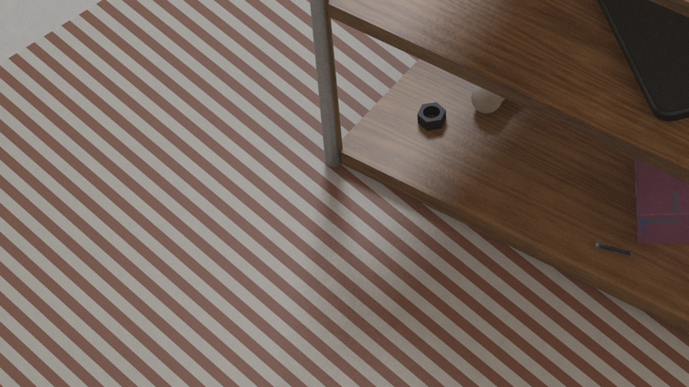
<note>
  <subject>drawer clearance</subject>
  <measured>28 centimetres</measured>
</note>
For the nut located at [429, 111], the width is 2 centimetres.
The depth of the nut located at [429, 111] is 200 centimetres.
